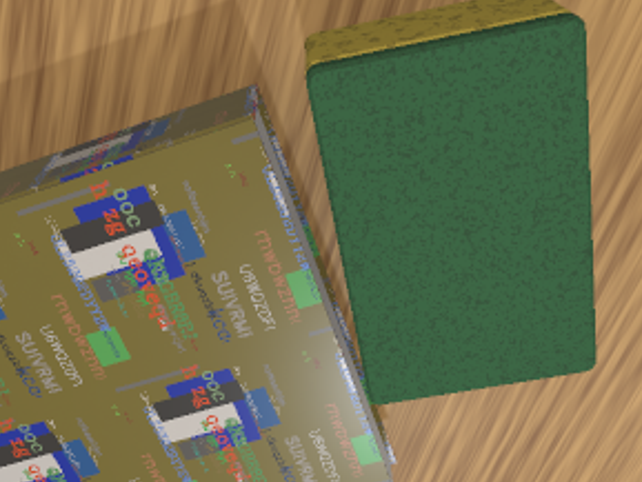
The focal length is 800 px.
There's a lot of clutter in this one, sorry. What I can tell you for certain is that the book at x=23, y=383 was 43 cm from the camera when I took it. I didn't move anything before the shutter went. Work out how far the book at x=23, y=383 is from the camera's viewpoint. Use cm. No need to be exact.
43 cm
